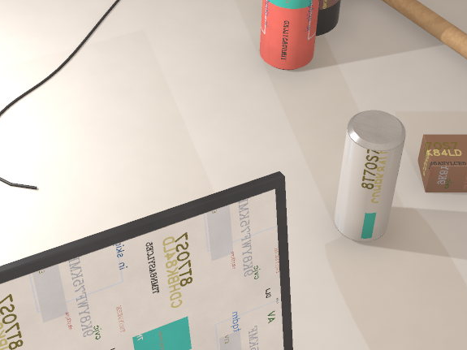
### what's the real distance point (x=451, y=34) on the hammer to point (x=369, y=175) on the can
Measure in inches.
13.8

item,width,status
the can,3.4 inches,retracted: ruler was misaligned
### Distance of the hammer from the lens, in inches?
45.8

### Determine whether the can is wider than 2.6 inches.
no

